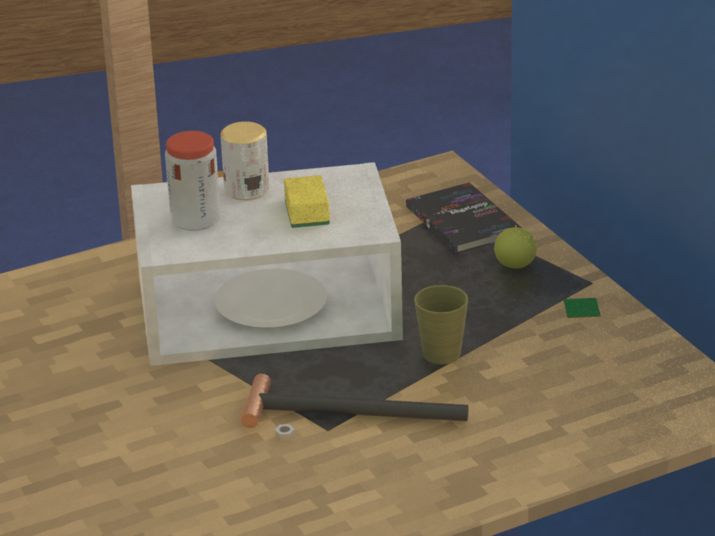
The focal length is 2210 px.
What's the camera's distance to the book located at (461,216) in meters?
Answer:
3.87 metres
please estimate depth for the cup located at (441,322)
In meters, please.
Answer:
3.44 metres
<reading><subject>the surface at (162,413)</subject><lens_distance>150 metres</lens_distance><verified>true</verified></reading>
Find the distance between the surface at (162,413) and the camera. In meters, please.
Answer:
About 3.4 metres, going by the photo. Is 150 metres a typo?
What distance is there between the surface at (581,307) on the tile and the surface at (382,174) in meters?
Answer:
0.58 metres
